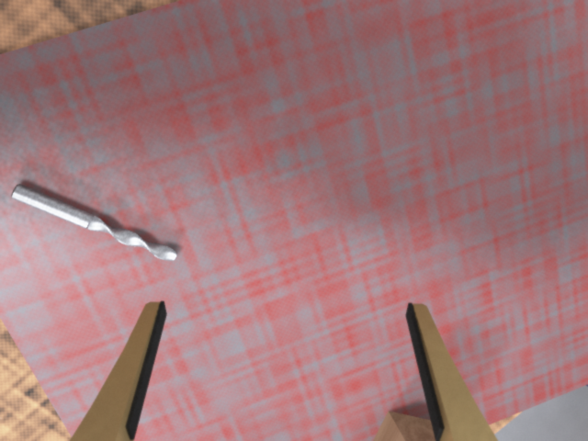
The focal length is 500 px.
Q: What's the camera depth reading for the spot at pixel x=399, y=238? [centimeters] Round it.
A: 24
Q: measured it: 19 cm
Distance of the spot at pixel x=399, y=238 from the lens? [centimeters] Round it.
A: 19
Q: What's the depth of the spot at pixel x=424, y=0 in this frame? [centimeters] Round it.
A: 16
